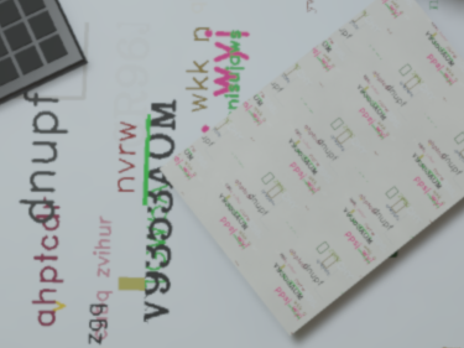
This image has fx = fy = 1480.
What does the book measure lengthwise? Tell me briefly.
Somewhere around 215mm.

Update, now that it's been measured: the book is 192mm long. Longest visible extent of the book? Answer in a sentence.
It's 192mm long.

